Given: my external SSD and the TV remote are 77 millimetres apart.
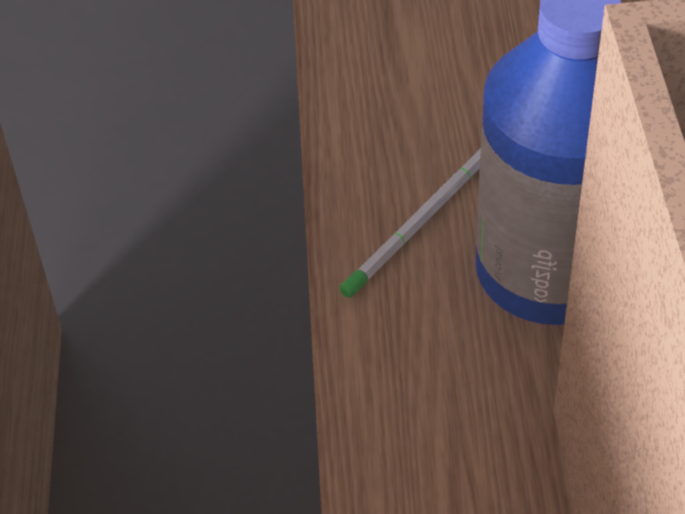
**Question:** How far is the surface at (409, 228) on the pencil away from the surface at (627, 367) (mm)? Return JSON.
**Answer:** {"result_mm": 223}

